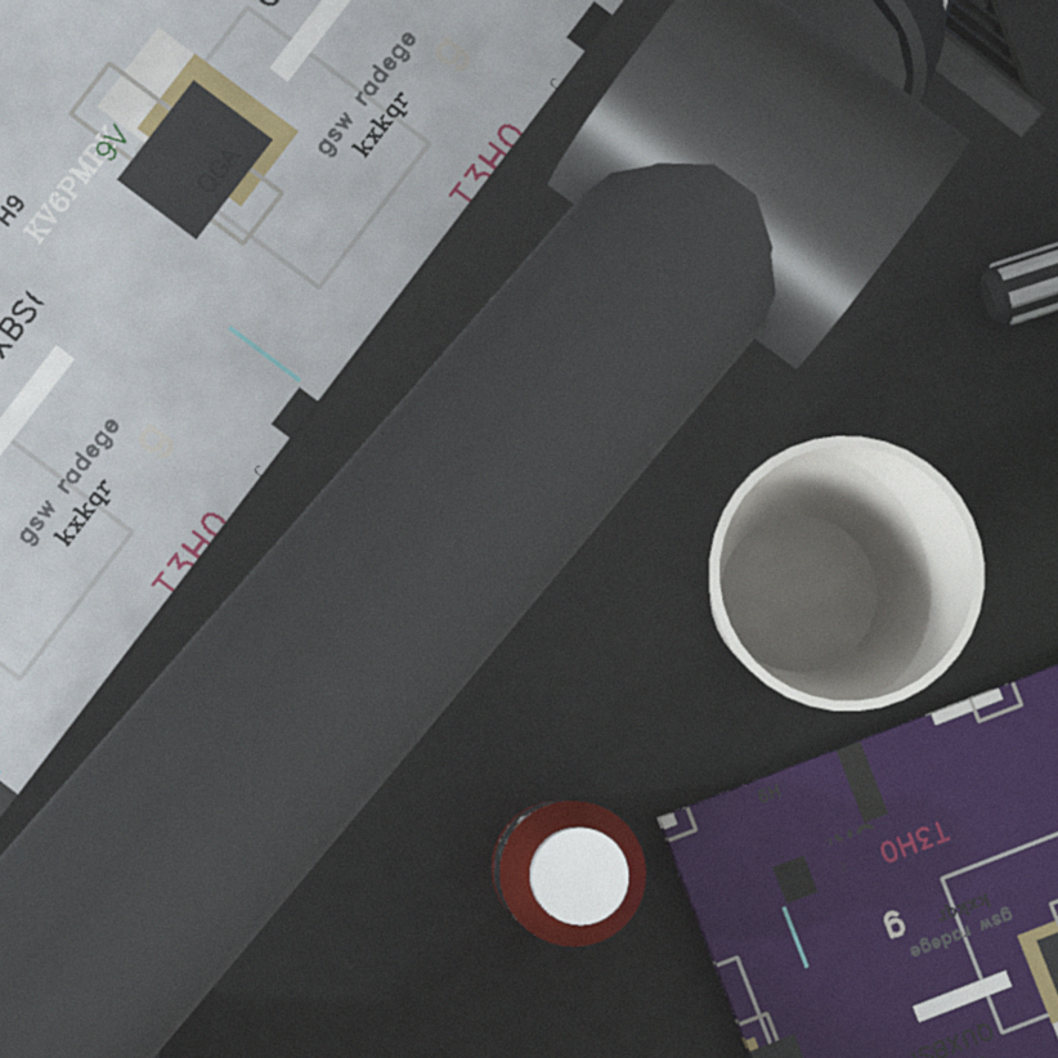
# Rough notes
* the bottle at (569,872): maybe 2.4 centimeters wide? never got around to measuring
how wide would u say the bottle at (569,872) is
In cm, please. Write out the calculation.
Depth ≈ 100.6 cm
Opposite edges: (492, 873), (645, 873)
Apparent size = 645 - 492 = 153 px
Focal length ≈ 3140 px
Real size = depth × apparent size / focal length = 100.6 × 153 / 3140 = 4.9 cm
